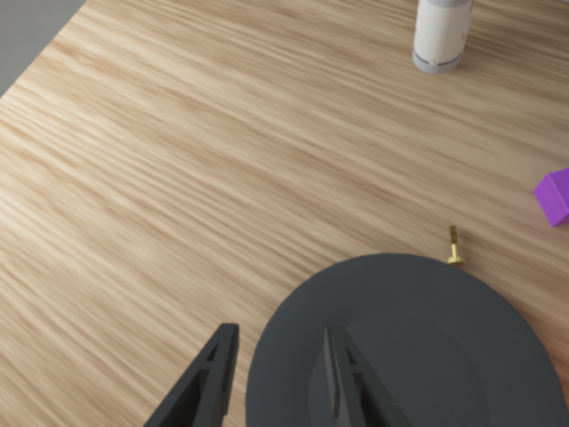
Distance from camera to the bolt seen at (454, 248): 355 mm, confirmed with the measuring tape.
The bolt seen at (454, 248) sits 355 mm from the camera.
